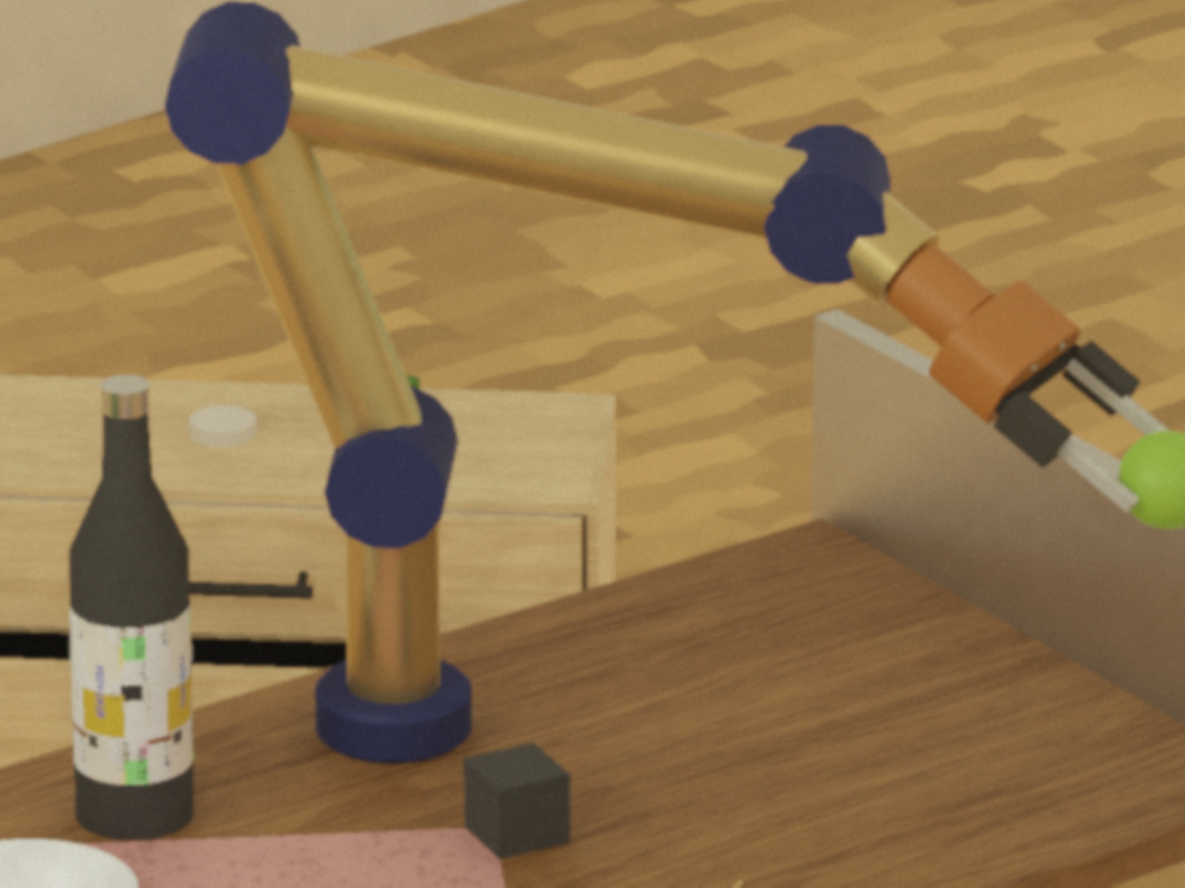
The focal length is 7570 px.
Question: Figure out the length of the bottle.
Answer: 0.31 meters

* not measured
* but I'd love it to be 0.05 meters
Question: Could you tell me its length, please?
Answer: 0.31 meters

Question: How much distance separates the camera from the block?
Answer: 4.79 meters

